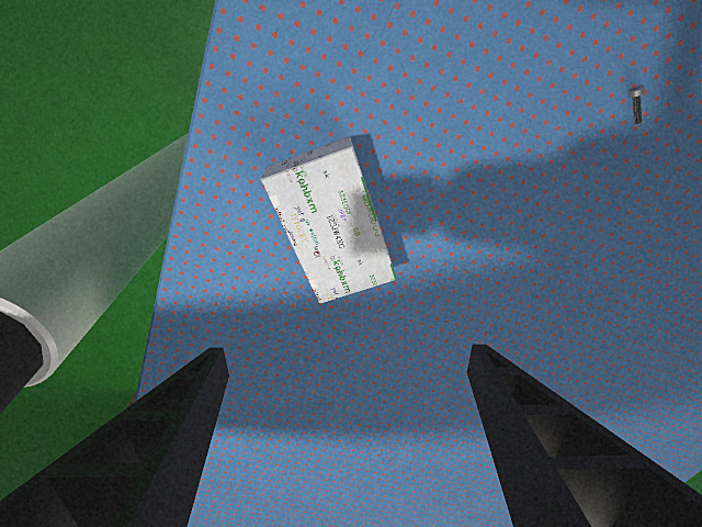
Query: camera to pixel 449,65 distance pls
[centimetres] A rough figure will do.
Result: 21 cm
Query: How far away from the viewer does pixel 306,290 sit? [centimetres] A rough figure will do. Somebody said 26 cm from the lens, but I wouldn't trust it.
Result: 28 cm
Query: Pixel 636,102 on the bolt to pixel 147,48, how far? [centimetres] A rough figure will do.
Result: 108 cm
